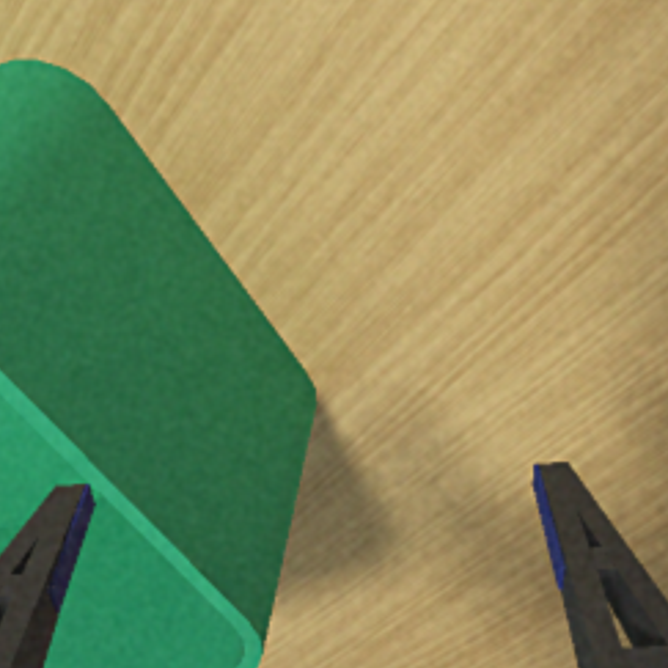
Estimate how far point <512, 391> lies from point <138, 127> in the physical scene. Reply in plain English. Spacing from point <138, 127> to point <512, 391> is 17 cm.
I get 17 cm.

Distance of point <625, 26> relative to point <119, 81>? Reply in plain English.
It comes to 16 cm.

